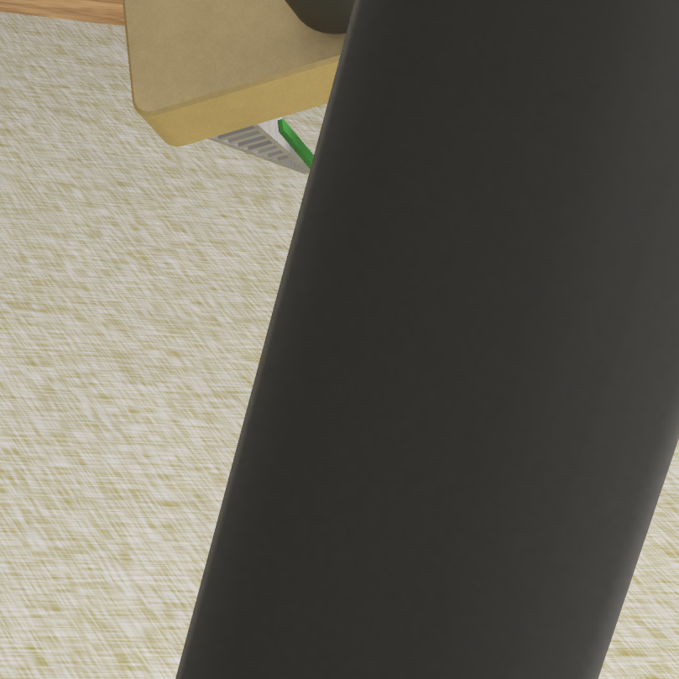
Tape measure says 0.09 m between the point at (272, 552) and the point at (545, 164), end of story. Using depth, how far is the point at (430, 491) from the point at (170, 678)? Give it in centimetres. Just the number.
77.5
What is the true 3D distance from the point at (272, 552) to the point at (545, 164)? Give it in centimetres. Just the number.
9
